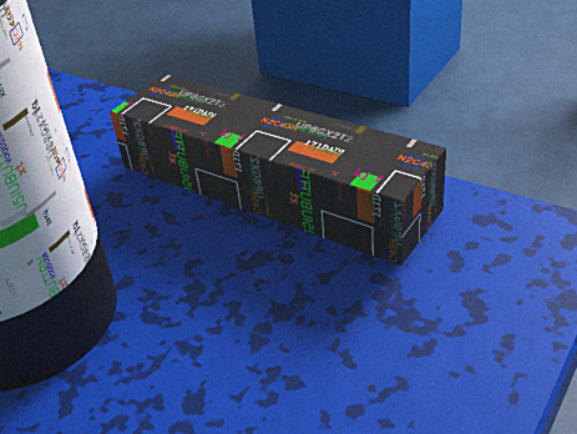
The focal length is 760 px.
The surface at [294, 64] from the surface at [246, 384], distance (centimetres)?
The distance is about 153 cm.
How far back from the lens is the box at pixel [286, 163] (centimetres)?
36 cm.
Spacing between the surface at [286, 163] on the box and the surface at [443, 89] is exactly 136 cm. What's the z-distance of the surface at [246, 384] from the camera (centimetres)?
Depth: 30 cm.
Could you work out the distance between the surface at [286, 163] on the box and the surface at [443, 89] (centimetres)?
According to the information above, 136 cm.
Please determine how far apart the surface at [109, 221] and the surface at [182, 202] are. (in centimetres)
I get 4 cm.
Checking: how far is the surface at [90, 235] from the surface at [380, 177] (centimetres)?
12 cm
